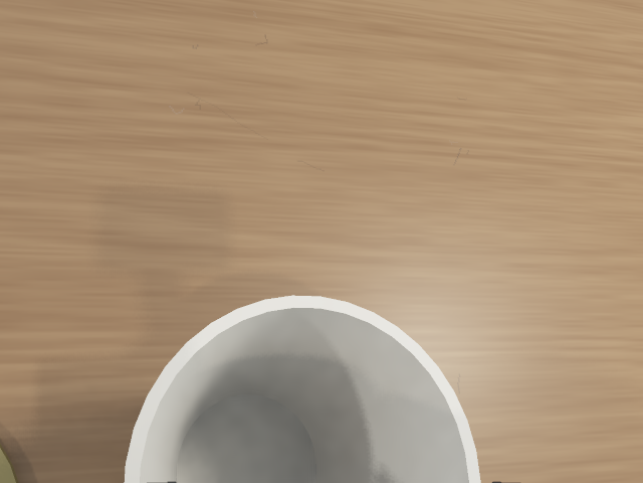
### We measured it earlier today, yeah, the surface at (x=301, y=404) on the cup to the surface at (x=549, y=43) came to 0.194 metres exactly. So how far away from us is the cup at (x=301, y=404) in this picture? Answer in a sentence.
That's 0.152 metres.

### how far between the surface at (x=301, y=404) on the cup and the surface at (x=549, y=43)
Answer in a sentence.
It comes to 0.194 metres.

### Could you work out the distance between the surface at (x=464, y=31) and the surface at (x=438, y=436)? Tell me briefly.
0.184 metres

